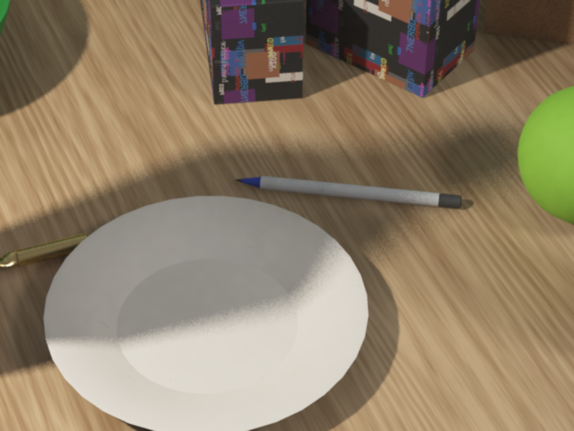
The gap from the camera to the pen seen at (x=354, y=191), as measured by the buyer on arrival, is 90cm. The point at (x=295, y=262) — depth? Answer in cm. 85.2
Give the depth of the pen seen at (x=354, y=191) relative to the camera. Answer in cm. 90
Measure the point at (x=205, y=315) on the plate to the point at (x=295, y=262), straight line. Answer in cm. 6.1
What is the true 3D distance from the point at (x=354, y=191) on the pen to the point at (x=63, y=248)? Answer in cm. 17.7
